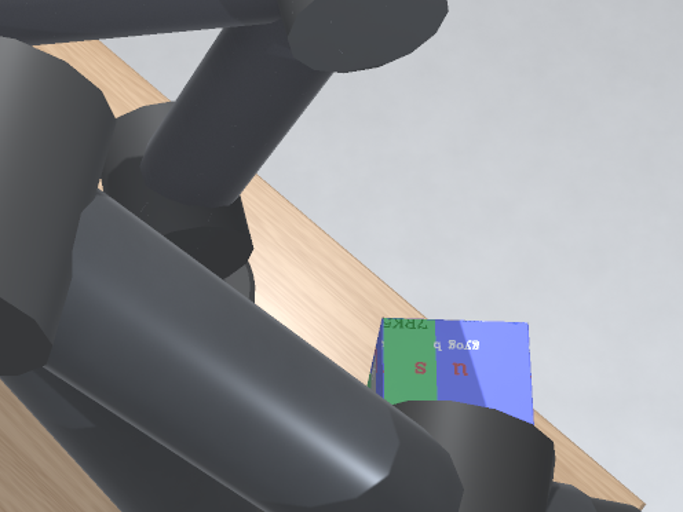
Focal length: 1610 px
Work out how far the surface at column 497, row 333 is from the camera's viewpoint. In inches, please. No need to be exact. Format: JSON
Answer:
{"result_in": 41}
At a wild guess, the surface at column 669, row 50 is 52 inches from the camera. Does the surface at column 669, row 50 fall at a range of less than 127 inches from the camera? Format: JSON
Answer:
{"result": true}
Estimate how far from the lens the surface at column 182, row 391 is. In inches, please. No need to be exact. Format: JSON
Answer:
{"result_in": 27}
